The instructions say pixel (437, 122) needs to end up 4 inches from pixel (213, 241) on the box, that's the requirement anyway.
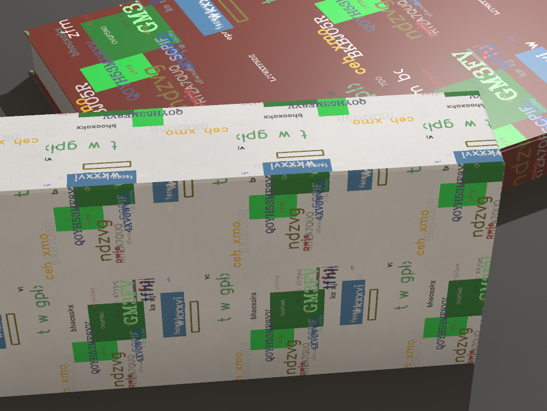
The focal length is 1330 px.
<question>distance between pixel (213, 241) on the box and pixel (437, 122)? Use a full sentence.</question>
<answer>From pixel (213, 241) on the box to pixel (437, 122) it is 3 inches.</answer>
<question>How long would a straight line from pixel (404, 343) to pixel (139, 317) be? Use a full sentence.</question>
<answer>From pixel (404, 343) to pixel (139, 317) it is 4 inches.</answer>
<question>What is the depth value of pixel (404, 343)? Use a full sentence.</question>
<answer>The distance from the camera to pixel (404, 343) is 18 inches.</answer>
